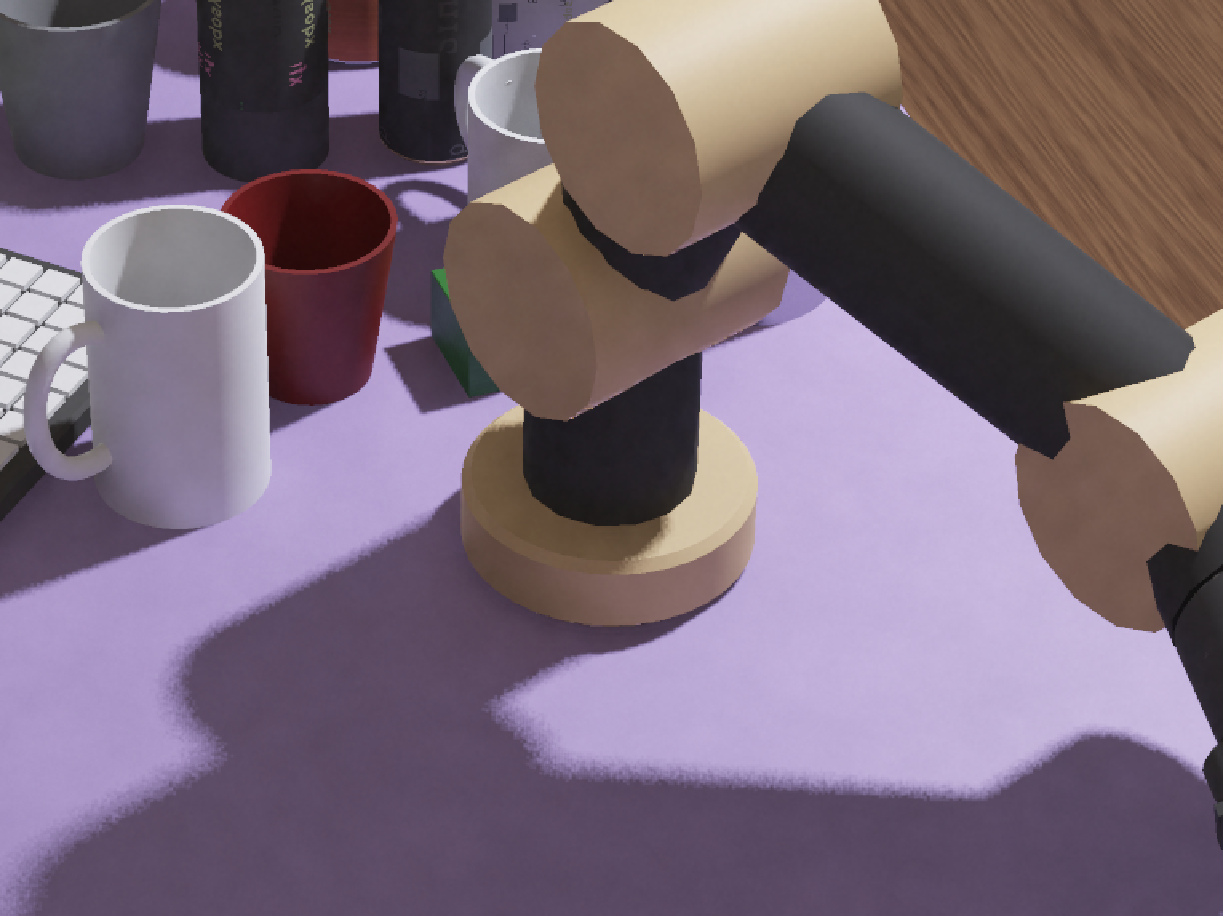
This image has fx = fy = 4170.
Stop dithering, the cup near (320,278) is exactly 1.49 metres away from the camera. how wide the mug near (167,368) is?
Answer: 0.08 metres
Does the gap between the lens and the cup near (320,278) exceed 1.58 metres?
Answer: no
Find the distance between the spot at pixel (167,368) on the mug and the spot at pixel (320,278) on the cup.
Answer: 0.08 metres
